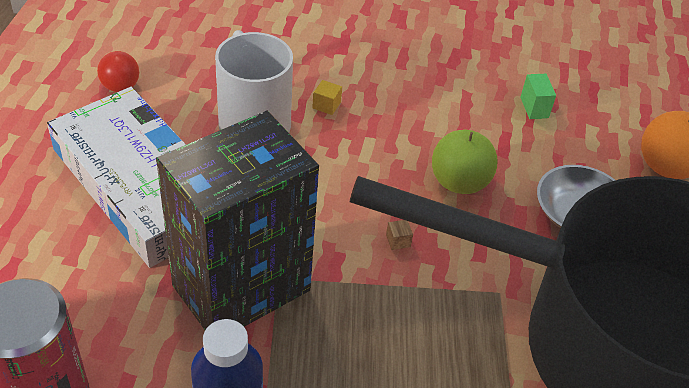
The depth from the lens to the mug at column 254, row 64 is 90.6 cm.
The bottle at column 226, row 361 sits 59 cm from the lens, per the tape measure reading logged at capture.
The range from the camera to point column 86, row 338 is 73.6 cm.
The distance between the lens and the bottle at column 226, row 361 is 59 cm.
